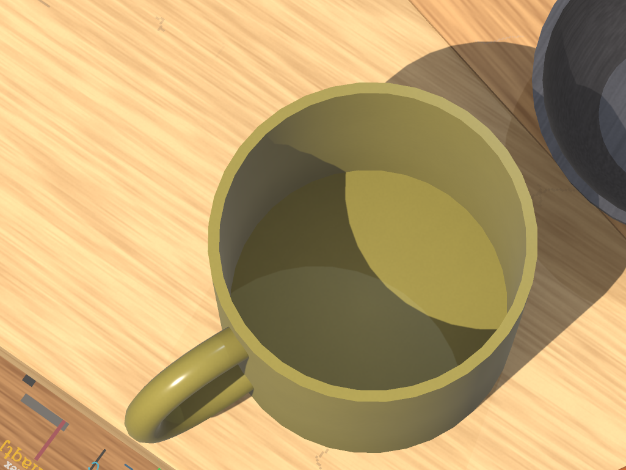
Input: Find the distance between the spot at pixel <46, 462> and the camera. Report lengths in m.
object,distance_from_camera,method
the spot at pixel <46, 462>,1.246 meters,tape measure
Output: According to the information above, 1.246 meters.
